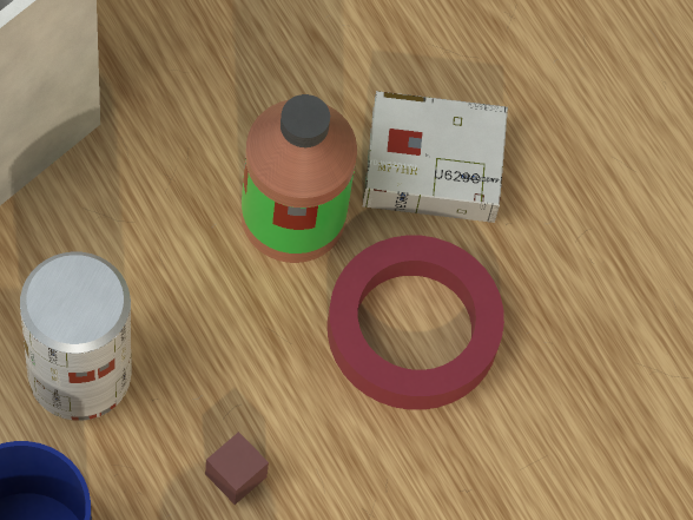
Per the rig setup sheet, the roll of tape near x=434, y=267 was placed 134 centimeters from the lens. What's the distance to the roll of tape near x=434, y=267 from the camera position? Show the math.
Depth ≈ 134.0 cm (as stated)
Answer: 134.0 cm
